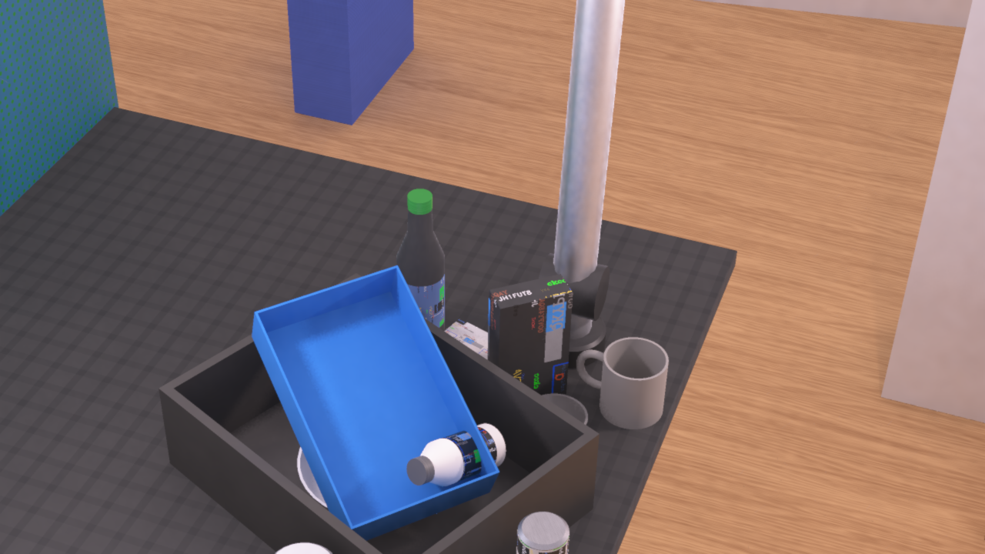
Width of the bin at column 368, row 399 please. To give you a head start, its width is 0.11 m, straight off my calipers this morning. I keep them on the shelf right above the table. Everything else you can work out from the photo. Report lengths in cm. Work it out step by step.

Physical size ≈ 11.0 cm (from the question)
No estimate is needed, so the answer is 11.0 cm.
